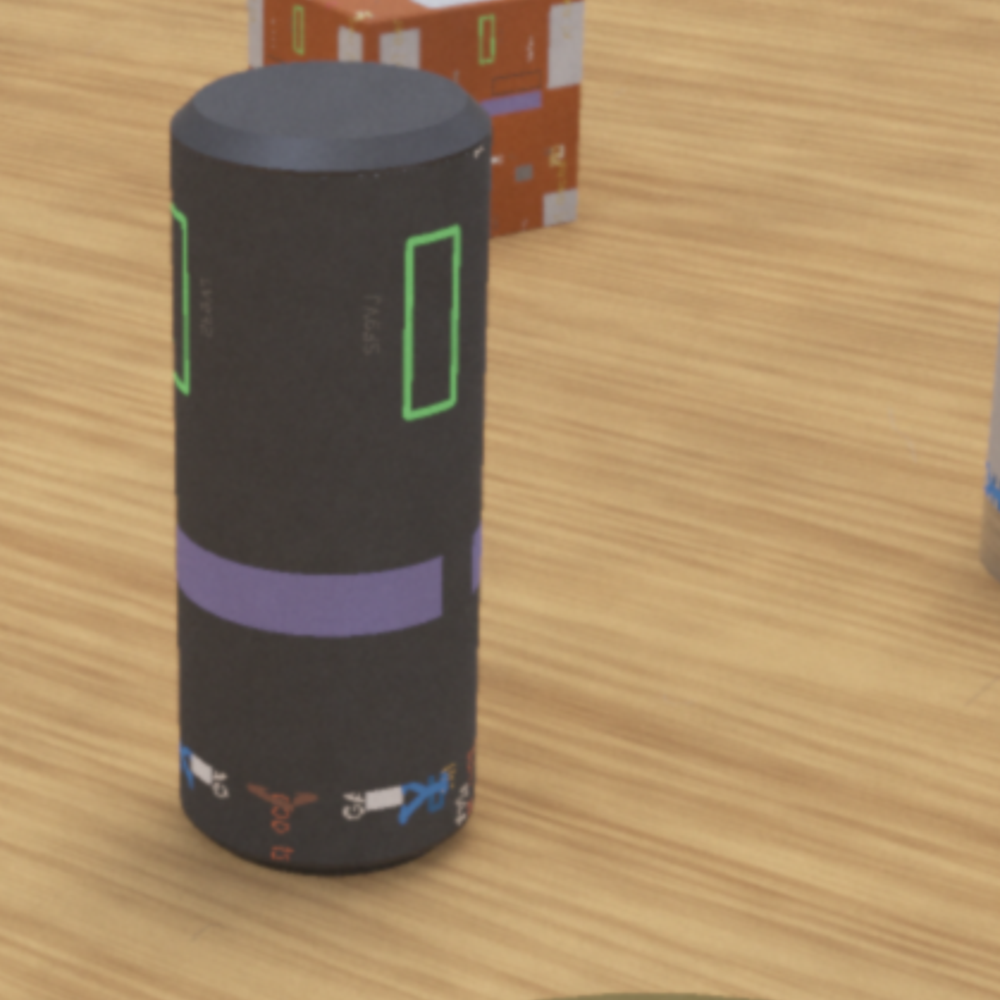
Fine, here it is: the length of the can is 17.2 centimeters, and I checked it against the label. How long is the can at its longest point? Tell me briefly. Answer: 17.2 centimeters.
